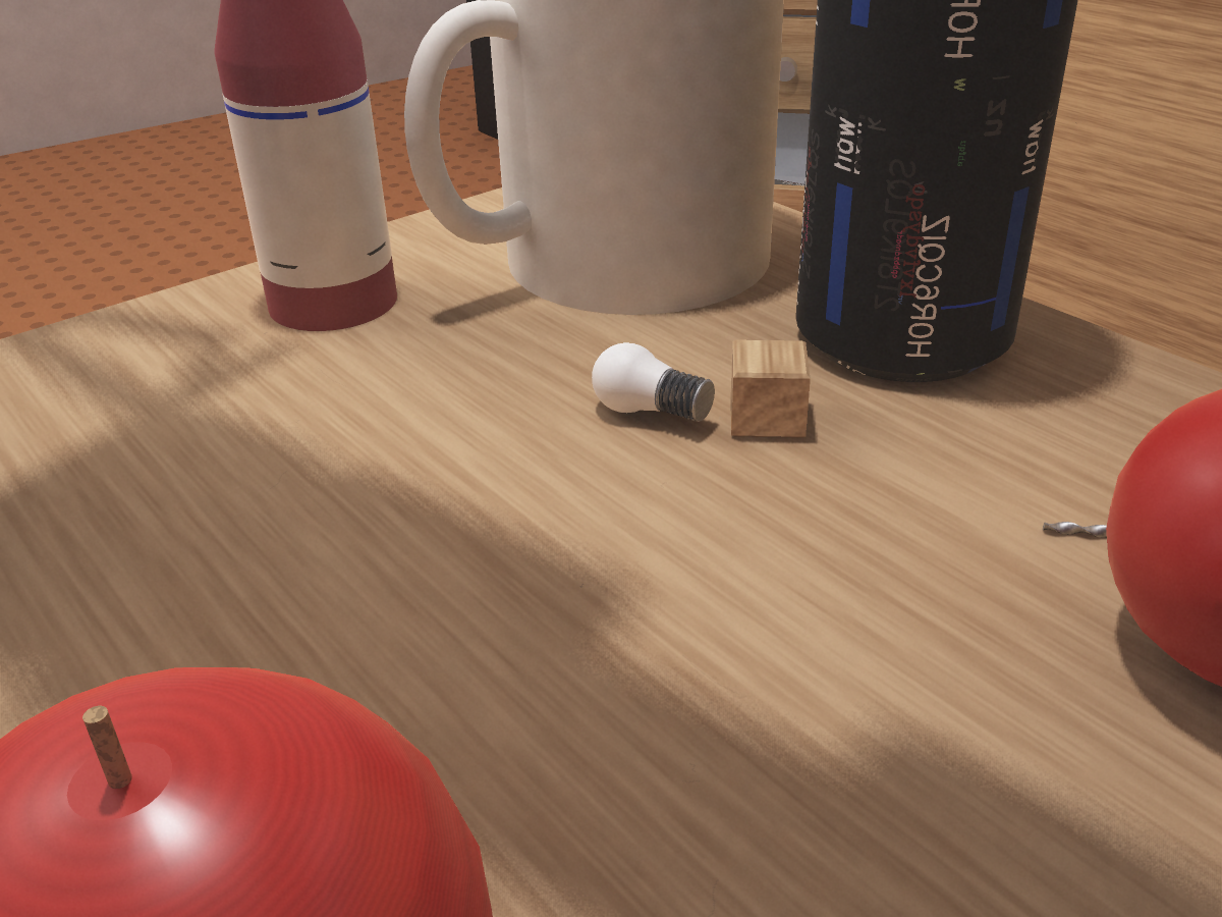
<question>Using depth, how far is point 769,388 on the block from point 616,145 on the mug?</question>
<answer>about 9 cm</answer>
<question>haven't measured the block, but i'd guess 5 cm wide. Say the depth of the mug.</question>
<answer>about 34 cm</answer>
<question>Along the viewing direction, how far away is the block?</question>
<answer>about 30 cm</answer>
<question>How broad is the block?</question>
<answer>about 2 cm</answer>
